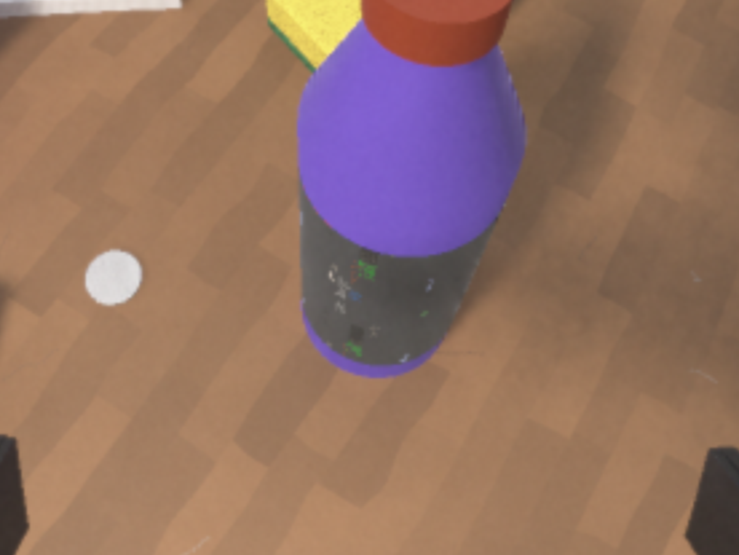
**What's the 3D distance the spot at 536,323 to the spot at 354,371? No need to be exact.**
7 centimetres.

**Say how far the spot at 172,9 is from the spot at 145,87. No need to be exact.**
5 centimetres.

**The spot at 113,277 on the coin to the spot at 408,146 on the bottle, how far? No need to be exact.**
17 centimetres.

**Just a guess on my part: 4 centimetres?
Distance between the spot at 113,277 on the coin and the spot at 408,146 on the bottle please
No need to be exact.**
17 centimetres.

